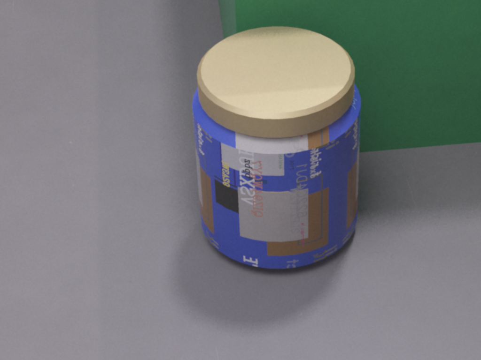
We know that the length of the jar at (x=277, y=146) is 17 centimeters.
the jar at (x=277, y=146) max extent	17 centimeters
